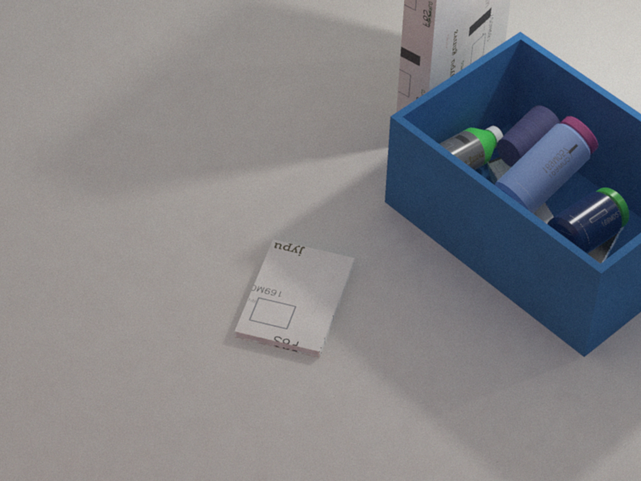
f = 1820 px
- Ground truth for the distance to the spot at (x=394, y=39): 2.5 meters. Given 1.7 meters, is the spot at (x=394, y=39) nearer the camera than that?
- No
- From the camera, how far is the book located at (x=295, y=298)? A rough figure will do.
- 2.2 meters
